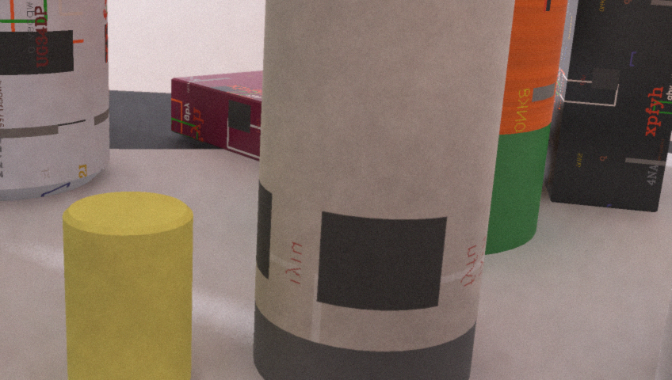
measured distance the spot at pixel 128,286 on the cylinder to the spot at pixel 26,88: 5.7 in
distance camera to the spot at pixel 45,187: 11.7 in
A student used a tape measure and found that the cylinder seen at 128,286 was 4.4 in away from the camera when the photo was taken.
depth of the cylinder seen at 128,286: 4.4 in
